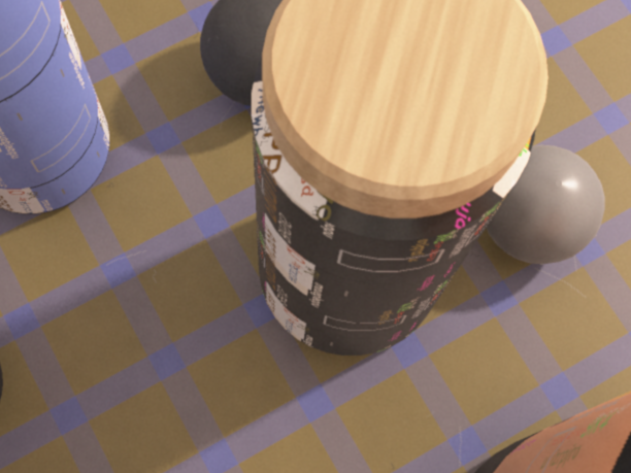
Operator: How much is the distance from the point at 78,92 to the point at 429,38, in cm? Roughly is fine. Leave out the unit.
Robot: 14
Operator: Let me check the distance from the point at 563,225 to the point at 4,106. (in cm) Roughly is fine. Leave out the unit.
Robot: 17
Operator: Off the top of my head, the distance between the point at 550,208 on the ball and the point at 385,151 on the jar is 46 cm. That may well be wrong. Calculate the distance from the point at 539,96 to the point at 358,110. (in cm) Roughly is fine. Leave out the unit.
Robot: 4
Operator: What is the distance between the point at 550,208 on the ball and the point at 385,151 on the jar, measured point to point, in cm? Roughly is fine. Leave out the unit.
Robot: 14
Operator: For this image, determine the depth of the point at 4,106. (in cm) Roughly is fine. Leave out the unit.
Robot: 26
